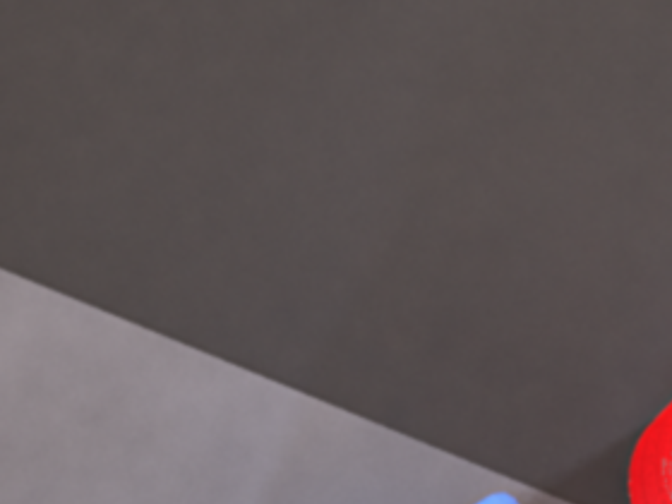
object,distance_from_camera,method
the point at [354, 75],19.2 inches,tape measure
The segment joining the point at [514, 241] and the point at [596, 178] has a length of 2.1 inches.
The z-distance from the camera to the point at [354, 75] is 19.2 inches.
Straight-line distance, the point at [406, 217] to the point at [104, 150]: 6.6 inches.
